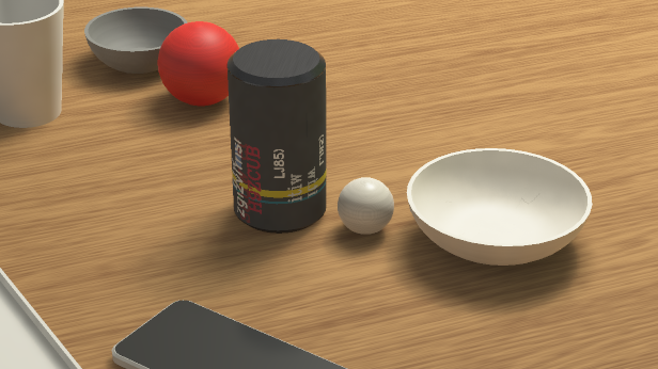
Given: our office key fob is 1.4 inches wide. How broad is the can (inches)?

2.5 inches

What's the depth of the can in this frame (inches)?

38.5 inches

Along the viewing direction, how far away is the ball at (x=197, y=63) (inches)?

44.5 inches

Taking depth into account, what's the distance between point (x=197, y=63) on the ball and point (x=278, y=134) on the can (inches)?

7.3 inches

